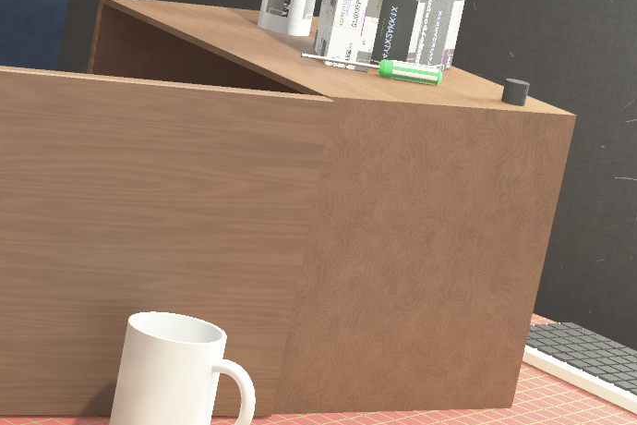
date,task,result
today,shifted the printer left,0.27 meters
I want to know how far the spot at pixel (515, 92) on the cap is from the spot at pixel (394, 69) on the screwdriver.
0.1 meters
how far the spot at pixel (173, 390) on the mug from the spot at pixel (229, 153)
0.19 meters
